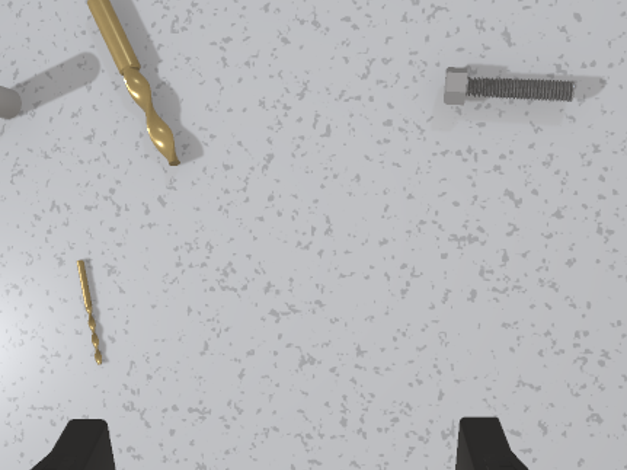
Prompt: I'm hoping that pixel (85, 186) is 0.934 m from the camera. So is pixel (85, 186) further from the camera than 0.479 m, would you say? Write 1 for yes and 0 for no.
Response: 0

